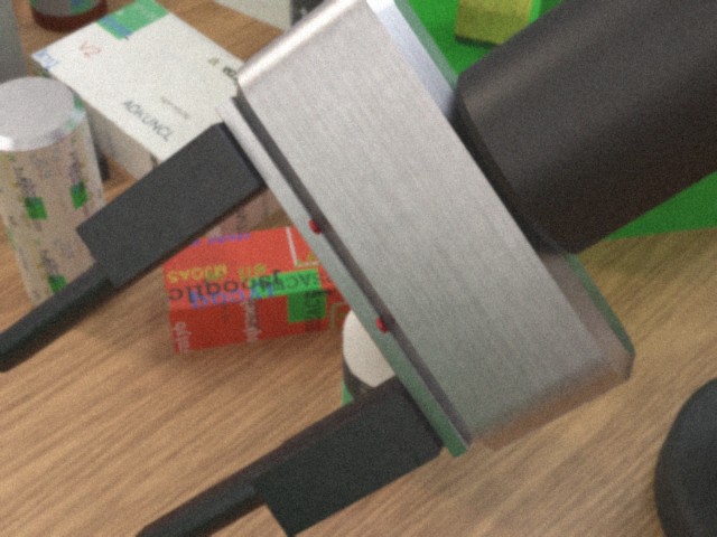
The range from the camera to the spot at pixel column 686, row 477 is 49.8 centimetres.
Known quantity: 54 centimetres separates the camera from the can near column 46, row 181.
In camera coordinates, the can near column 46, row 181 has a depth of 54 centimetres.
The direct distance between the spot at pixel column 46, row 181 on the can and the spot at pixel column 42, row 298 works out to 9.9 centimetres.
